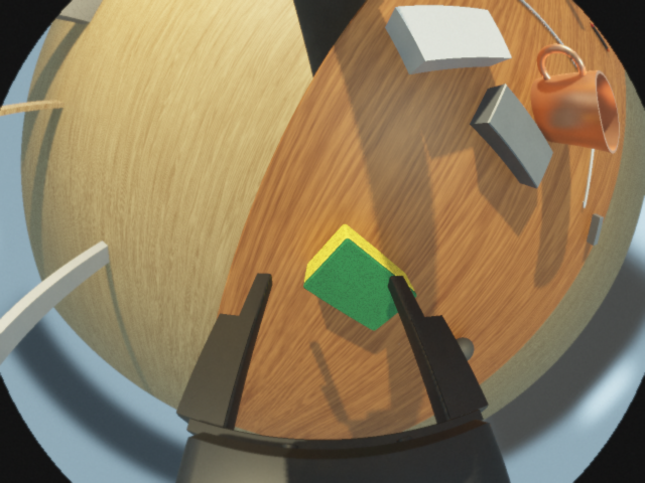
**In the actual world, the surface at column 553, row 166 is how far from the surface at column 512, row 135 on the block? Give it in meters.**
around 0.133 m

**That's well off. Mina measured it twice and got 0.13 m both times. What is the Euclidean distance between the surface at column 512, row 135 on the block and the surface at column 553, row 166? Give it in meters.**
0.13 m

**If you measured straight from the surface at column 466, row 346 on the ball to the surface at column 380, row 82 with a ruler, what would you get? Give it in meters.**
around 0.324 m

